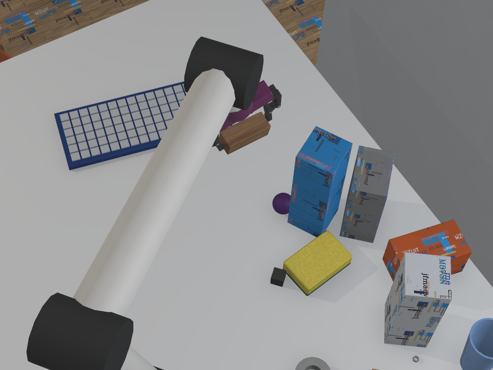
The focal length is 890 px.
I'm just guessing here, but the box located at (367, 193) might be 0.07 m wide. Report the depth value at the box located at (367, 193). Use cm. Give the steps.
Physical size ≈ 6.4 cm
Edge pixels: (348, 190), (386, 198)
Size in pixels = √((386 − 348)² + (198 − 190)²) = 39 px
Distance = focal length × physical size ÷ size in pixels = 890 × 6.4 ÷ 39 = 146.1 cm
